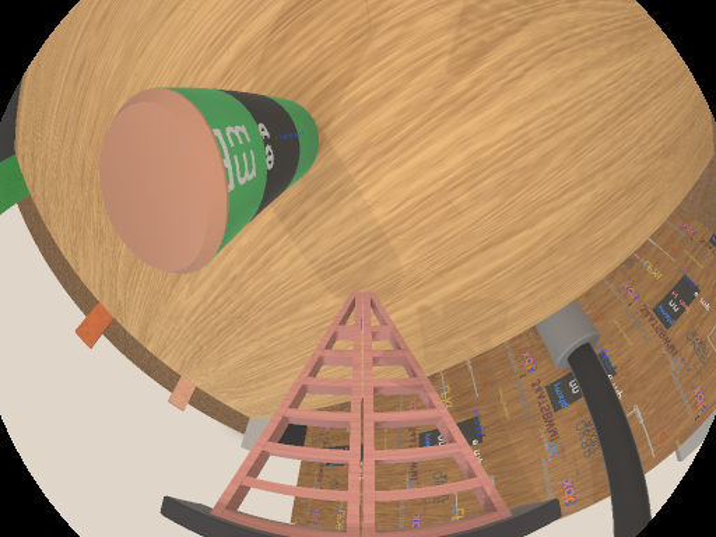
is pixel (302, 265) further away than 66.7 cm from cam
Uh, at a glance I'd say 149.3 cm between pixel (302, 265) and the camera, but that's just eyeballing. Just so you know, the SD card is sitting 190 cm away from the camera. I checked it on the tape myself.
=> Nope
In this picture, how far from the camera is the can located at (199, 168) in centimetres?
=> Relative to the camera, the can located at (199, 168) sits at a depth of 4.7 cm.
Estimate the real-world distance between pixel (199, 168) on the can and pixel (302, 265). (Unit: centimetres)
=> Measured point to point, pixel (199, 168) on the can and pixel (302, 265) are 16.5 cm apart.
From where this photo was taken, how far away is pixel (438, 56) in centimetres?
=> Seen from the camera, pixel (438, 56) lies at a depth of 10.9 cm.
